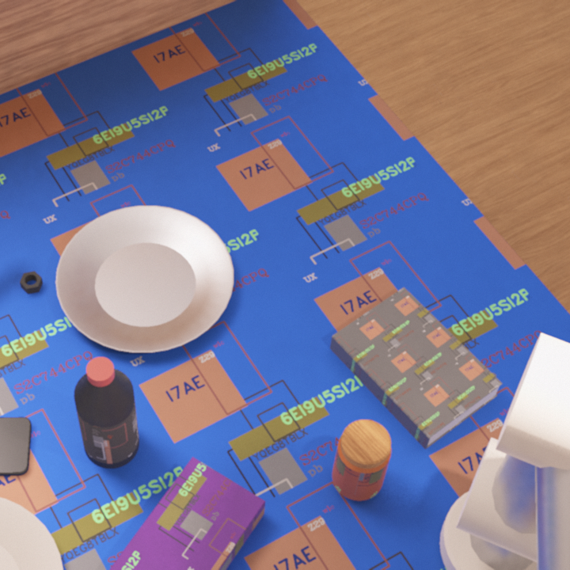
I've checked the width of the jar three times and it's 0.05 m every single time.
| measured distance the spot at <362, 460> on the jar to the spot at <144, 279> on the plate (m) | 0.35 |
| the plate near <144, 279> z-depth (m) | 1.33 |
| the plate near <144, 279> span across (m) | 0.2 |
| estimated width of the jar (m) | 0.05 |
